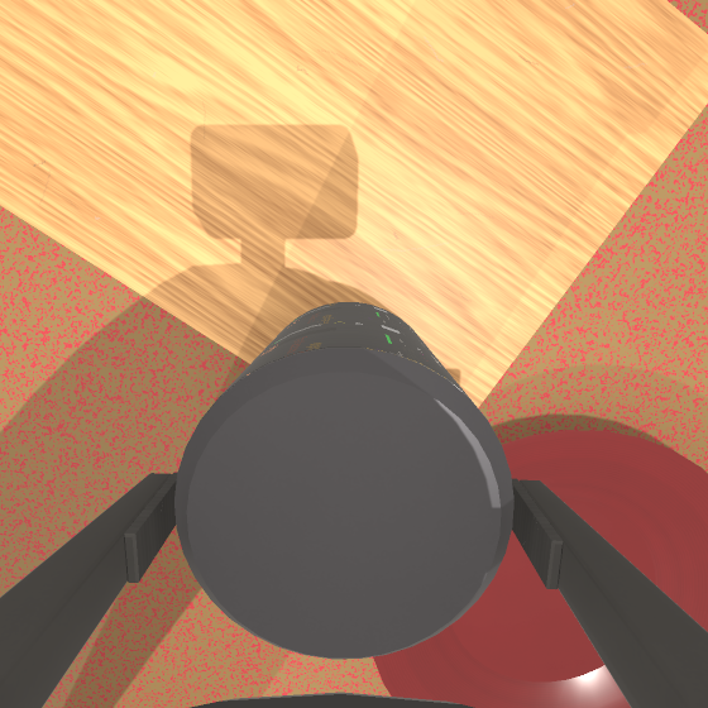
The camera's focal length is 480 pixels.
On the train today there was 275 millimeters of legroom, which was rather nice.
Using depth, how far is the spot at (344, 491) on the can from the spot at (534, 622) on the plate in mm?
about 184 mm
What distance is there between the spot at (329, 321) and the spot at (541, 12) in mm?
about 148 mm
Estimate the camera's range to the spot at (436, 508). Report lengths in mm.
about 101 mm
